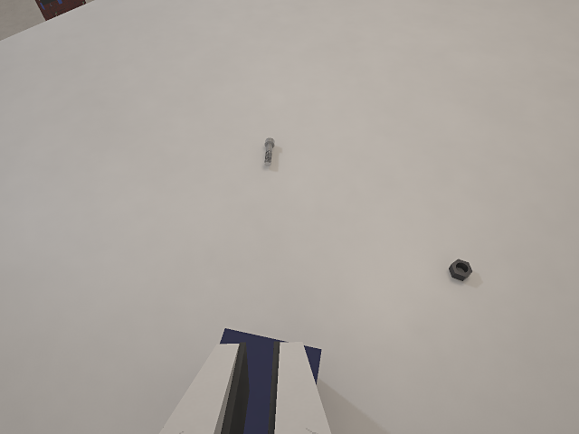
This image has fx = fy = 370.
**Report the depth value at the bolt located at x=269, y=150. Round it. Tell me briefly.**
Along the camera's viewing axis, the bolt located at x=269, y=150 is 0.34 m out.

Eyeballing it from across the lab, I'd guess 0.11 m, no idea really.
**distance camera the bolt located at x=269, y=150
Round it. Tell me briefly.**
In camera coordinates, the bolt located at x=269, y=150 has a depth of 0.34 m.

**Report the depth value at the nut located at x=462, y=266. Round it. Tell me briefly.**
Relative to the camera, the nut located at x=462, y=266 sits at a depth of 0.27 m.

